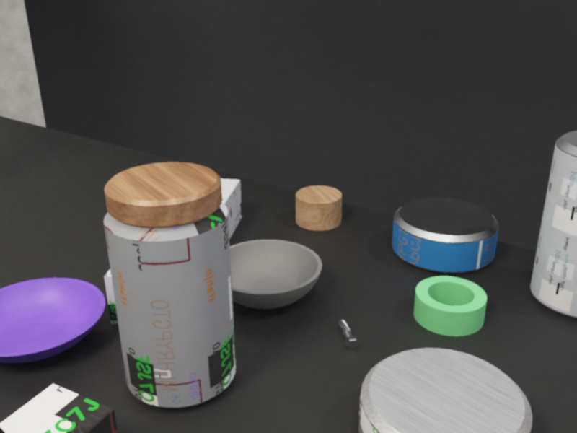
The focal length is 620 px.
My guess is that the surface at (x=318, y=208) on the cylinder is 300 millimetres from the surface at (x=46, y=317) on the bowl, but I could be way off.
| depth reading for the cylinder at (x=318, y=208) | 562 millimetres |
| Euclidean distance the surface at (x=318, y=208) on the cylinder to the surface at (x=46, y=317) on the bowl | 246 millimetres |
